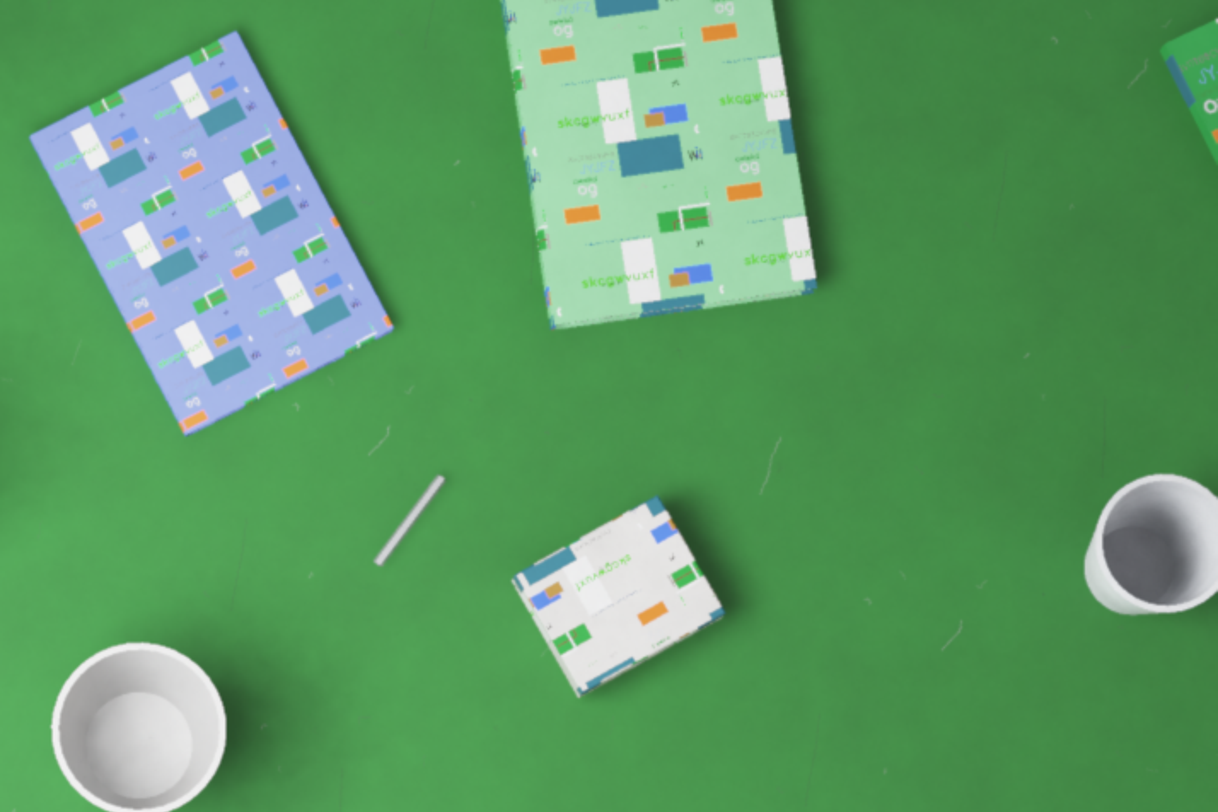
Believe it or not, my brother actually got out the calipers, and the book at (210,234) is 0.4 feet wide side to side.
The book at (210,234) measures 0.4 feet across.
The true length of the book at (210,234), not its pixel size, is 0.6 feet.
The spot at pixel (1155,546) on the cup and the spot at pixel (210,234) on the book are 1.7 feet apart.
